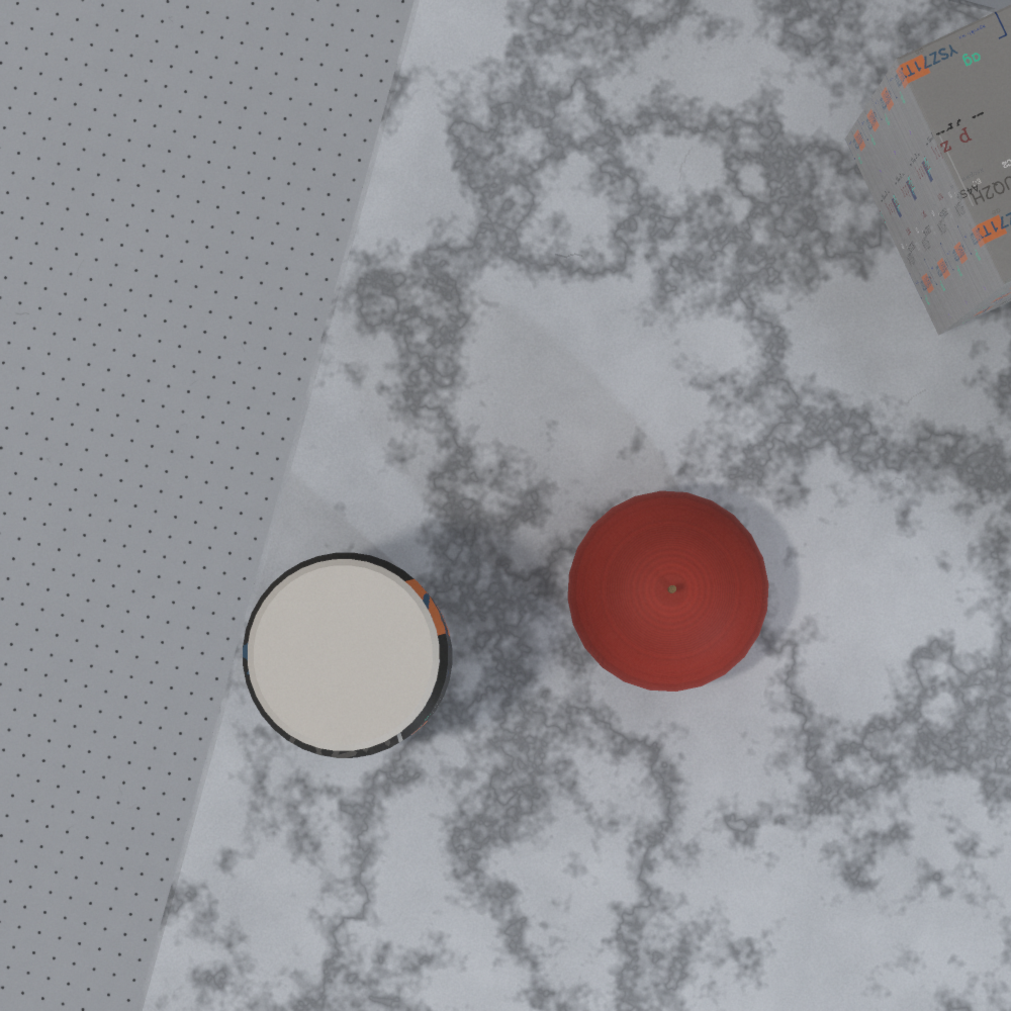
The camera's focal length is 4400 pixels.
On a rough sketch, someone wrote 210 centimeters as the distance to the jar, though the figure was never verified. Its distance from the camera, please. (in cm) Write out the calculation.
Actual size ~ 6.5 cm
Edge pixels: (267, 722), (423, 589)
Size in pixels = sqrt((423 - 267)**2 + (722 - 589)**2) = 205 px
Depth = focal length * actual size / size in pixels = 4400 * 6.5 / 205 = 139.5 cm
